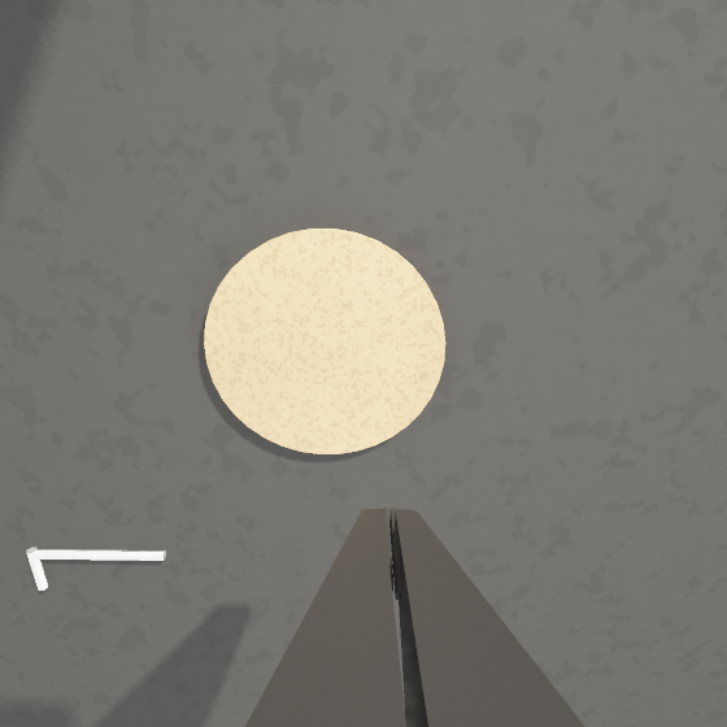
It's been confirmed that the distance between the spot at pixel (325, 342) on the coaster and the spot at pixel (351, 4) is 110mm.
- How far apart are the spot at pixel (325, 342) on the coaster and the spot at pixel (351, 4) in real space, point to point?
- That's given as 110mm.
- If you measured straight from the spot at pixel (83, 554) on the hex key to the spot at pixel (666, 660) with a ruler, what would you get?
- 320mm
